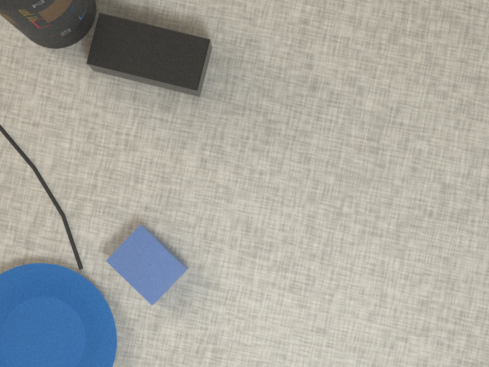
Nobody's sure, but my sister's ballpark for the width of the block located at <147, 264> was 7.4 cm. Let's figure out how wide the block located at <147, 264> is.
Just about 5.8 cm.

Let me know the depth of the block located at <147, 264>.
80.3 cm from the camera.

